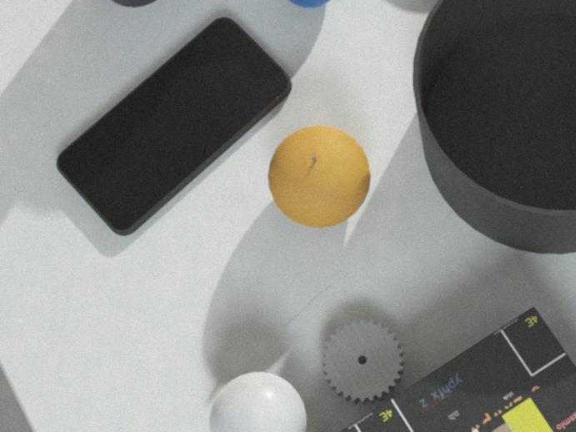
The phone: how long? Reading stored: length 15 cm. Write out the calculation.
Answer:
Actual span ≈ 15.0 cm (from the question)
Answer: 15.0 cm
